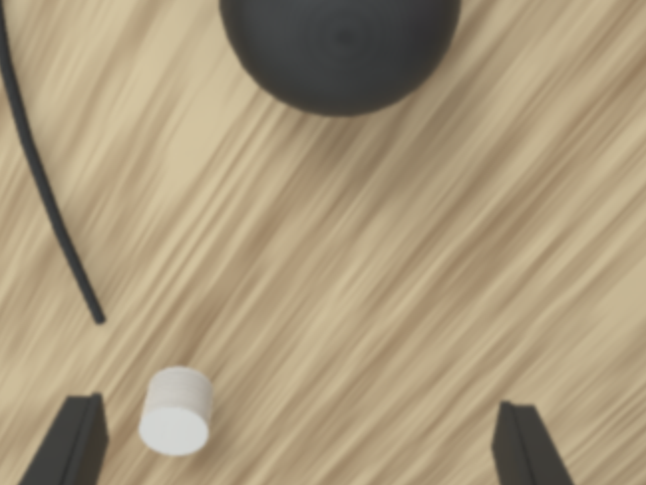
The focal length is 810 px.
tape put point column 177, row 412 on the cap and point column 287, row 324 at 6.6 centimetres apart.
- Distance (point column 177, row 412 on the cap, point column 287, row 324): 6.6 centimetres.
